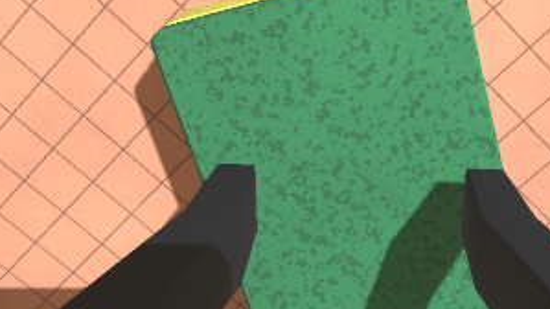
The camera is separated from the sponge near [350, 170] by 15 centimeters.
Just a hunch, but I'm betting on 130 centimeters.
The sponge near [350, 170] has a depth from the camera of 15 centimeters.
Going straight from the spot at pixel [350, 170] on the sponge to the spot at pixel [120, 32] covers 6.5 centimeters.
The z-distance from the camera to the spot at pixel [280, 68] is 14.4 centimeters.
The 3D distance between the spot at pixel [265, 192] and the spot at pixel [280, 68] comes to 2.8 centimeters.
